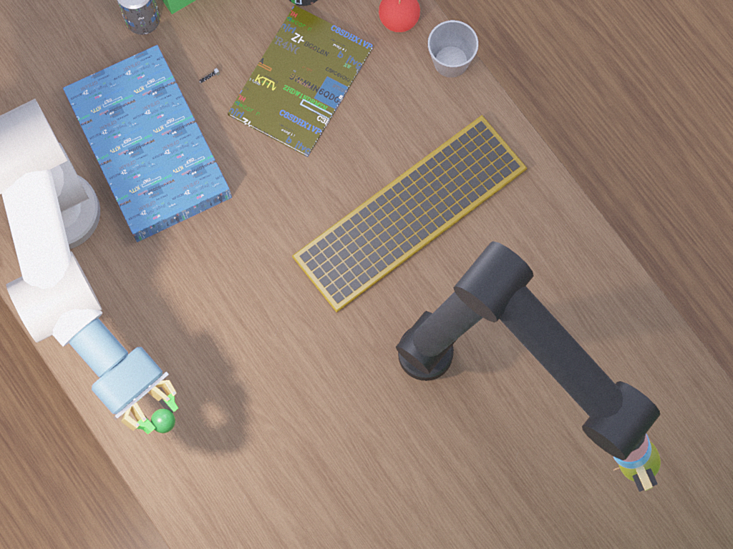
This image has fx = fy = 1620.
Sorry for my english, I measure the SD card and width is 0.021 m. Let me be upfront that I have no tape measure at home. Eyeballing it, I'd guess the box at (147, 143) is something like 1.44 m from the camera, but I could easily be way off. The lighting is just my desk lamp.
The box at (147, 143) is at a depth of 2.89 m.
